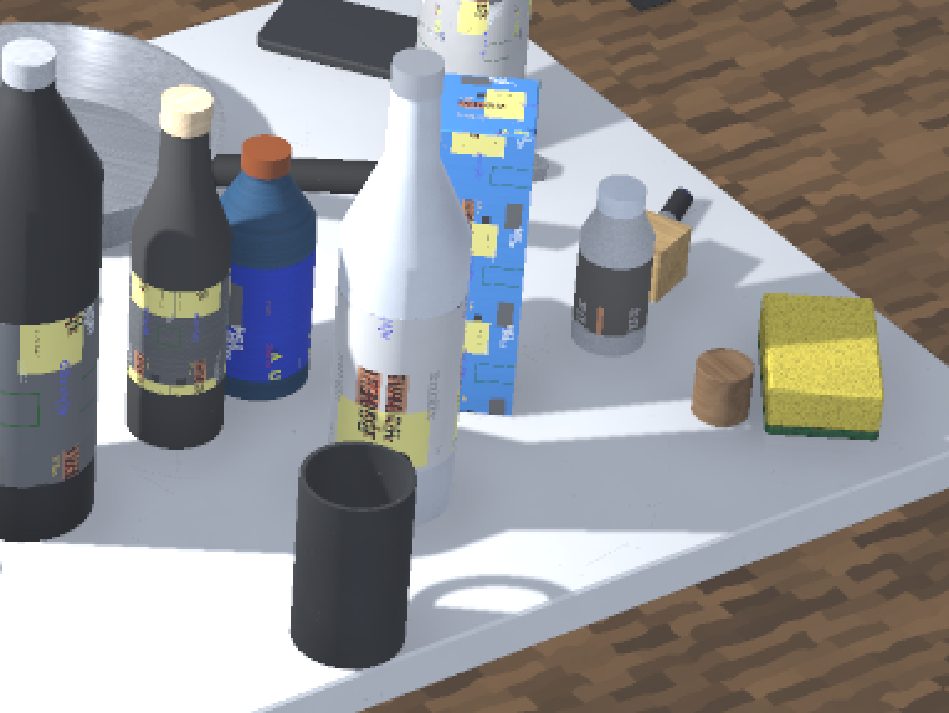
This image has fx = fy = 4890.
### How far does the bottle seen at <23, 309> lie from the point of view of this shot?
2.79m.

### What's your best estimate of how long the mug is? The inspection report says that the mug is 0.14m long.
0.14m.

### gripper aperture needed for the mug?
0.07m.

